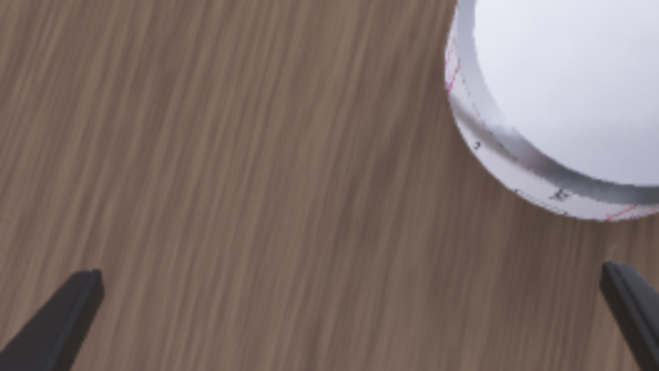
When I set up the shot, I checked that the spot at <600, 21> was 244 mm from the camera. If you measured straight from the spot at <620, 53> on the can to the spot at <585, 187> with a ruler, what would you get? 45 mm.
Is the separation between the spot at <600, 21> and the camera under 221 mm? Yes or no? No.
